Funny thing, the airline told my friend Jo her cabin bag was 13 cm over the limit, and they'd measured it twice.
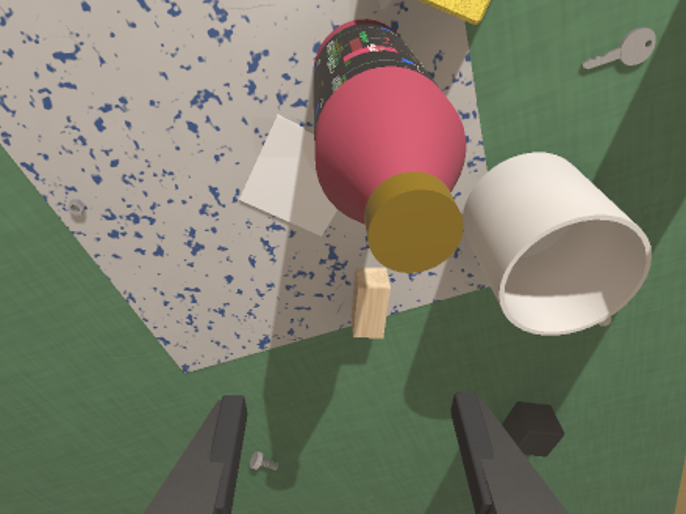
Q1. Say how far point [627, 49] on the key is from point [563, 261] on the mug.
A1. 14.4 cm

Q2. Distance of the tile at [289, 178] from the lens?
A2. 34.7 cm

